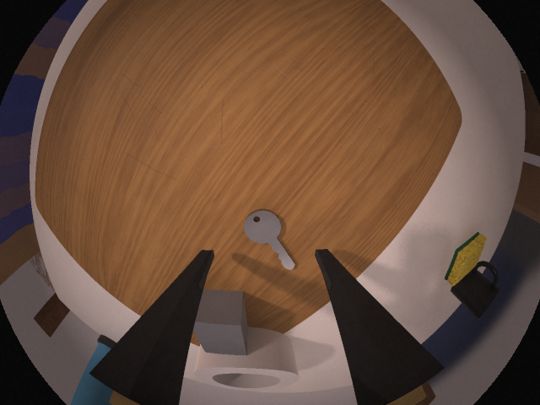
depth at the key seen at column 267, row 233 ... 114 millimetres.
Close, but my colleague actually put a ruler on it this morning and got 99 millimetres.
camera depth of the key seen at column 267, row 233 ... 99 millimetres.
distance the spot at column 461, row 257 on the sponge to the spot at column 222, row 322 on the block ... 266 millimetres.
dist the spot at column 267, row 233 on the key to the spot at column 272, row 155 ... 42 millimetres.
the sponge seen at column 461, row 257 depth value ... 120 millimetres.
